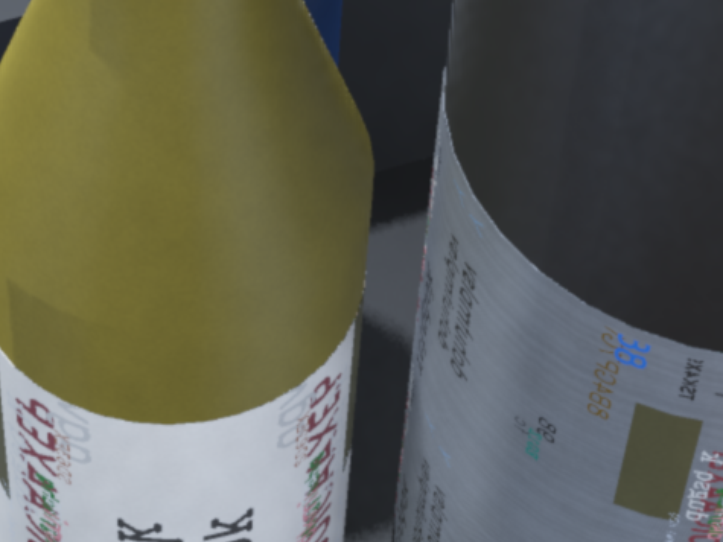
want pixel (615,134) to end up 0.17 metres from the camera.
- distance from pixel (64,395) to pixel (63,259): 0.03 metres
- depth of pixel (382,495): 0.55 metres
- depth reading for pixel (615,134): 0.35 metres
